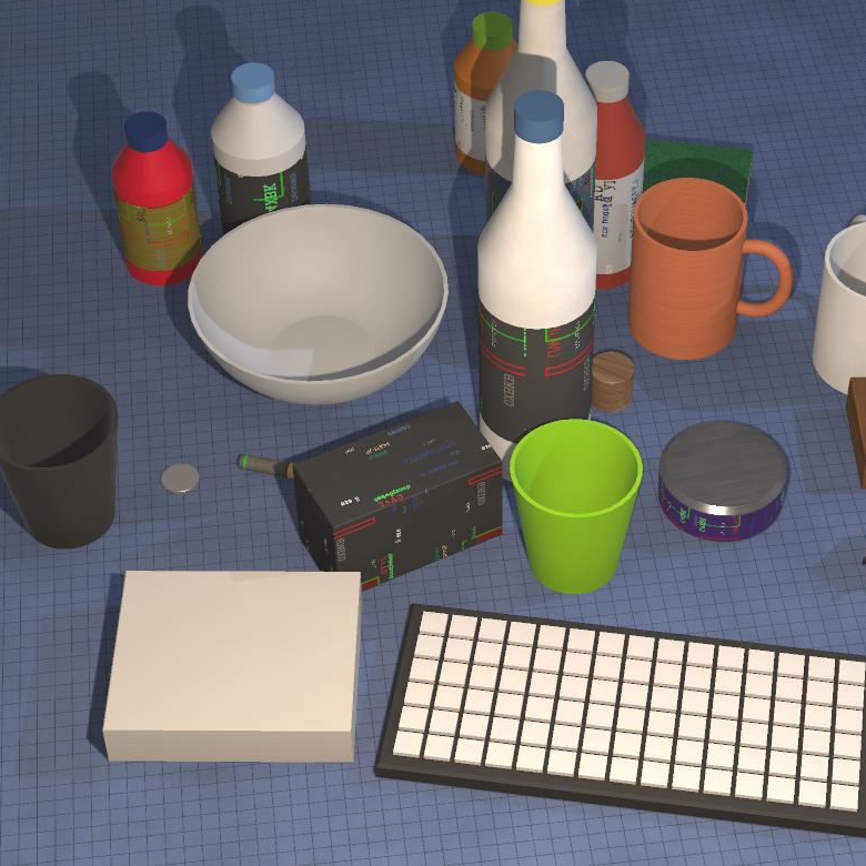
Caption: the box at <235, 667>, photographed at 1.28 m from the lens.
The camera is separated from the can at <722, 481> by 1.37 m.
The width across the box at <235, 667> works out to 0.13 m.
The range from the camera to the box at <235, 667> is 1.28 m.
